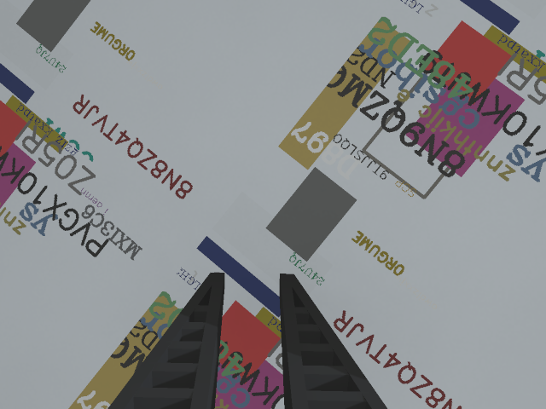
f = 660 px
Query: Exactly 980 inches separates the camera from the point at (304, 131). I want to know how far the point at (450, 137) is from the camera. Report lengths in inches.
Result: The depth is 6.1 inches.
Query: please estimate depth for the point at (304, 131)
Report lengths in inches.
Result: 980 inches can't be right. It looks like about 6.3 inches.
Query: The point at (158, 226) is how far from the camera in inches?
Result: Roughly 6.4 inches from the viewpoint.
